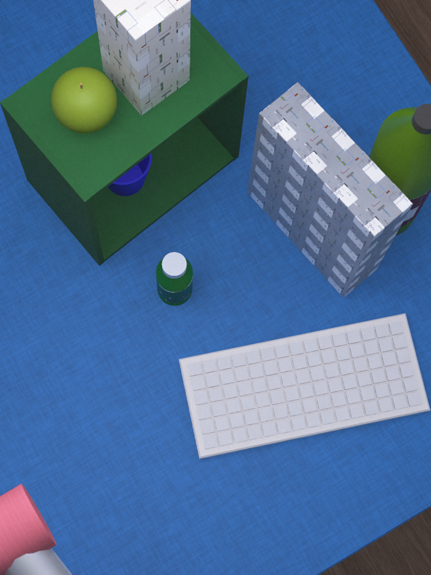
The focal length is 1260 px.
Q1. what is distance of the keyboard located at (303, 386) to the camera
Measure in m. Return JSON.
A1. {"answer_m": 1.61}

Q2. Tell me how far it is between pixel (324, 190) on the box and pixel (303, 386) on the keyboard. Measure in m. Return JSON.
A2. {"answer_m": 0.3}

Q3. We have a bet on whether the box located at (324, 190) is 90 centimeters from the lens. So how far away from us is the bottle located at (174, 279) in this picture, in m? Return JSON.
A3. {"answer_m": 1.55}

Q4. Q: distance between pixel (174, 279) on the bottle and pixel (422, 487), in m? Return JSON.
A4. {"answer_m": 0.41}

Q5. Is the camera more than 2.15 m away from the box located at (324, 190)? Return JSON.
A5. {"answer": false}

